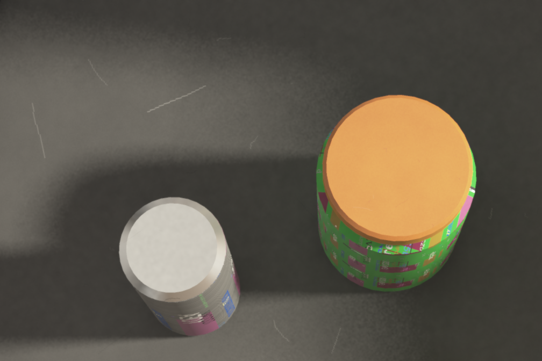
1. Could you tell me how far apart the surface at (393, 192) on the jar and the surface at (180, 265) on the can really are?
About 11.1 cm apart.
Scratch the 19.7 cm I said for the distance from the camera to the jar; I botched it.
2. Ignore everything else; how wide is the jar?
Maybe 7.9 cm.
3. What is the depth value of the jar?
The camera is 78.7 cm from the jar.
